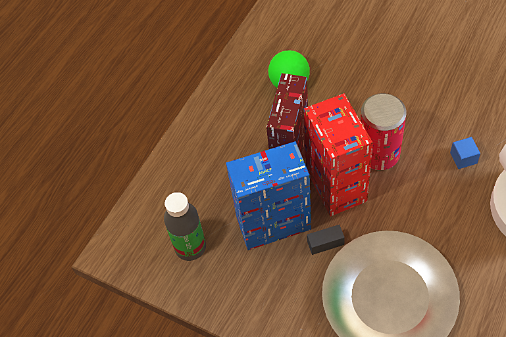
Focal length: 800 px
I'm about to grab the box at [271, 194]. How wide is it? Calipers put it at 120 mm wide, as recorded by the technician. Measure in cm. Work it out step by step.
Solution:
Real size ≈ 12.0 cm, as given
No estimate is needed, so the answer is 12.0 cm.
